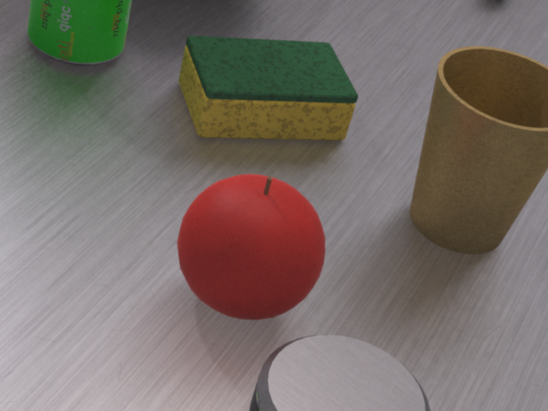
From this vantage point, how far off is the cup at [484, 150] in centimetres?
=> It's roughly 67.5 cm from the lens.
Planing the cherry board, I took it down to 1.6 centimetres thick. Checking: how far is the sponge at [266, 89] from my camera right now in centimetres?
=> It's 76.1 cm away.
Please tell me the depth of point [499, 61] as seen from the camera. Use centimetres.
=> That's 73 cm.
